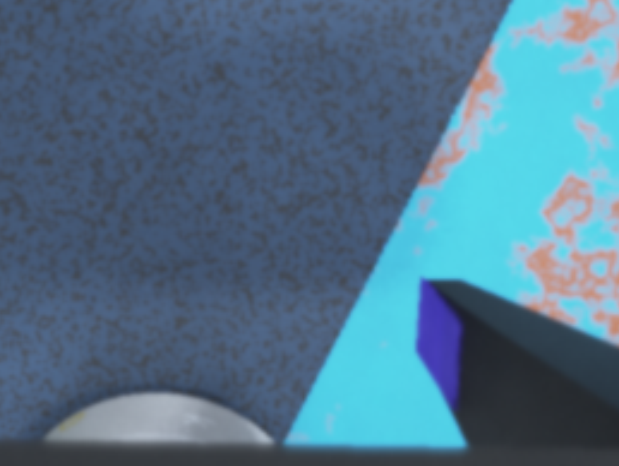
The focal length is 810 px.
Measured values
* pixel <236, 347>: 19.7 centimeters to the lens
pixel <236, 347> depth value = 19.7 centimeters
